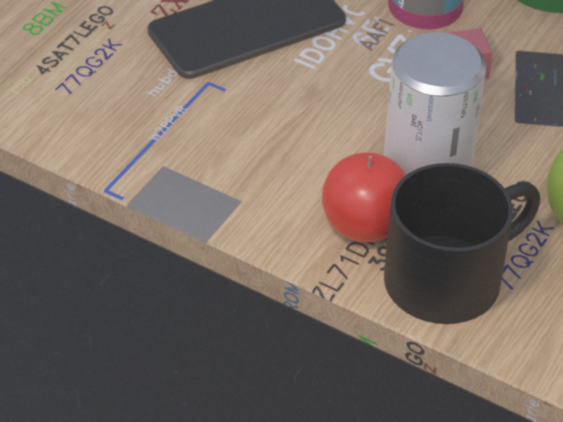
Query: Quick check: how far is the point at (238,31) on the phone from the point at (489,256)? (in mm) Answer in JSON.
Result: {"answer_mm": 344}
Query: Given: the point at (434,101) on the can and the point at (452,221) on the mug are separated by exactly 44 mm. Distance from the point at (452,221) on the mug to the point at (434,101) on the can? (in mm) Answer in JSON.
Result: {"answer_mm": 44}
